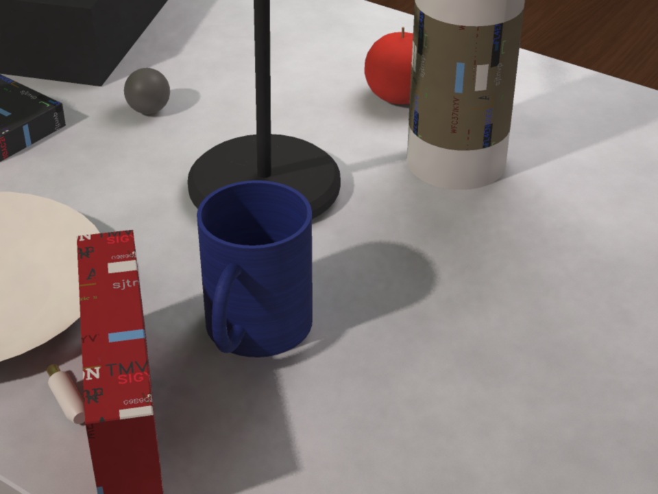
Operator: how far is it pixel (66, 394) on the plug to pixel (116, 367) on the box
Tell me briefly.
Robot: About 10.6 cm.
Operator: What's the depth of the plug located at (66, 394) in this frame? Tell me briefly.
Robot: Somewhere near 79.7 cm.
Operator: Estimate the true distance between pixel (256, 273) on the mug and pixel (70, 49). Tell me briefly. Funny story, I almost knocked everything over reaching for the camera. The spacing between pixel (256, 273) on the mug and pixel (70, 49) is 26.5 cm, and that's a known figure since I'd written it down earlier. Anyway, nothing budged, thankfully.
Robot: I get 26.5 cm.
